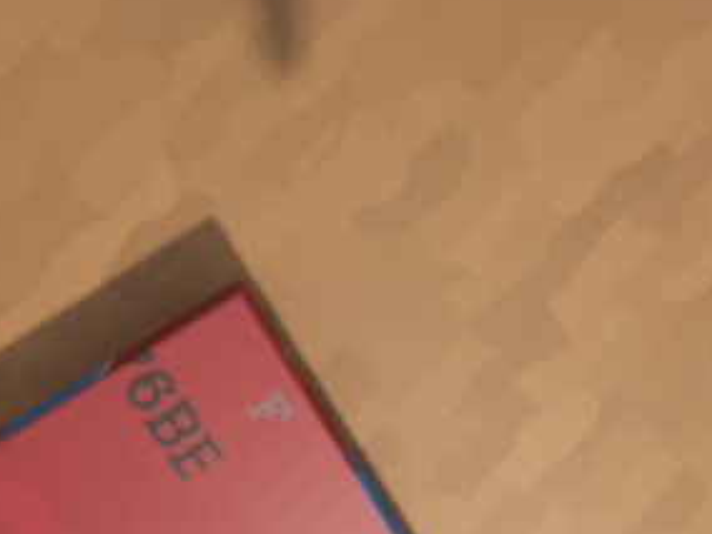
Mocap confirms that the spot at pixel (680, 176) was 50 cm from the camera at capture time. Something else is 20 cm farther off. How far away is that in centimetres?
70 cm
